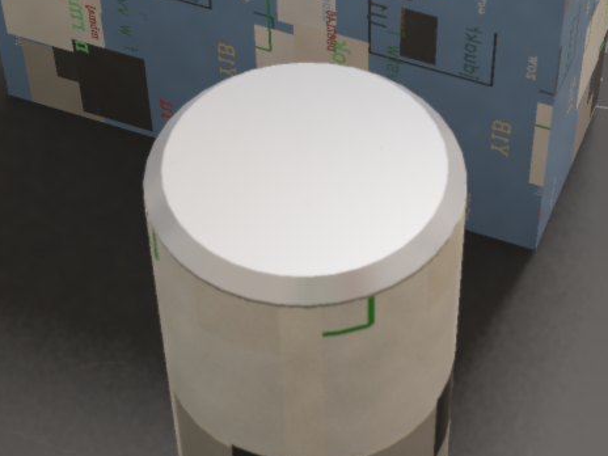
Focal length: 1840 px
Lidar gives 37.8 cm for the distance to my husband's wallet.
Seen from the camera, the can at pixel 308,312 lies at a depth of 35.6 cm.
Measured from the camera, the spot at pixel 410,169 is 37.1 cm away.
